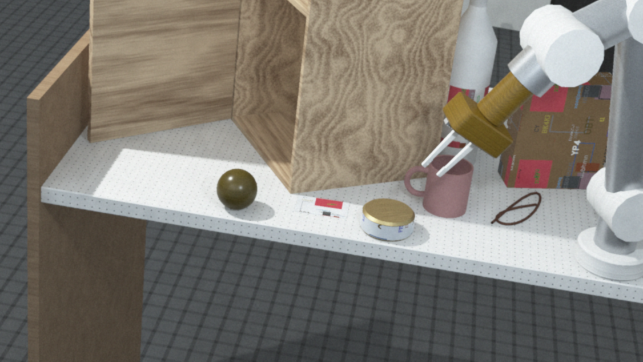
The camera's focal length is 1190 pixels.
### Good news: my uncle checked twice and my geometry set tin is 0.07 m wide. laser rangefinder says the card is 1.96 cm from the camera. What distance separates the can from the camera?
Approx. 1.87 m

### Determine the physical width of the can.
Approx. 0.08 m

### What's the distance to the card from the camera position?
I think there's been a mix-up: it looks like 1.96 m, not 1.96 cm.

